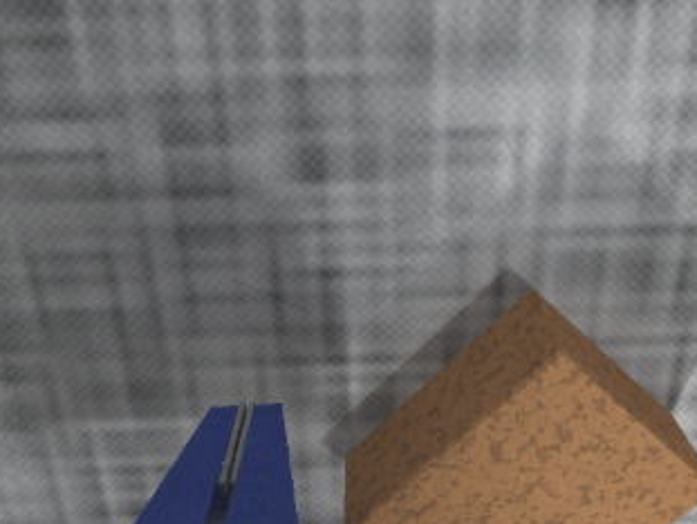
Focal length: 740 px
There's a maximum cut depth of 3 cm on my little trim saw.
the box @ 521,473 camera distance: 15.3 cm
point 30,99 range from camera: 15.3 cm
